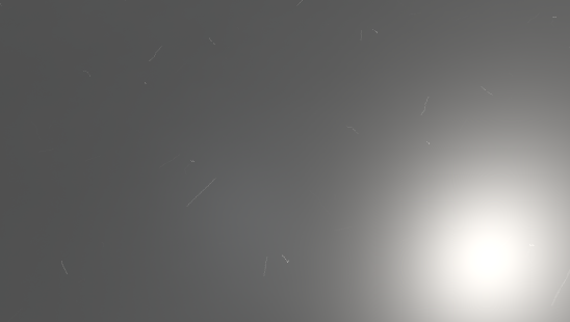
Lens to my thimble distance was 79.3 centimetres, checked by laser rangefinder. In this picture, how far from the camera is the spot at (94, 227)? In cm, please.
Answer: 28.4 centimetres.
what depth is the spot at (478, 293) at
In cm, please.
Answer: 24.7 centimetres.
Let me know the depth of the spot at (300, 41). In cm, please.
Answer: 37 centimetres.
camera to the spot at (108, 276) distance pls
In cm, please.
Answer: 26.5 centimetres.
